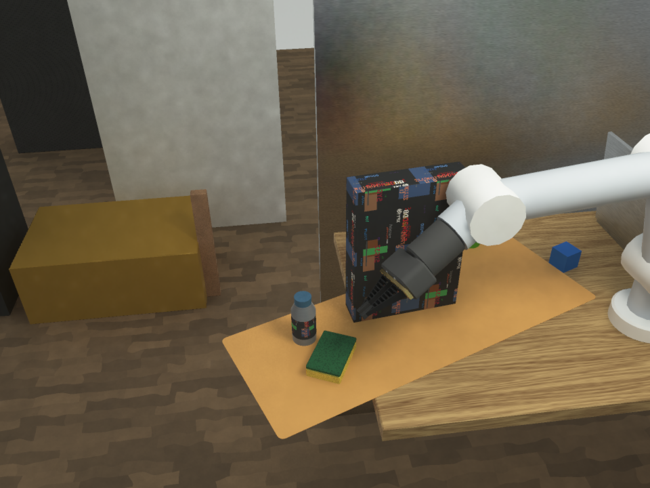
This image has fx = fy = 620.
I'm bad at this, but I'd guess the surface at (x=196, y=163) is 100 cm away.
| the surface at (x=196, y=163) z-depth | 285 cm |
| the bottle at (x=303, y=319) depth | 106 cm |
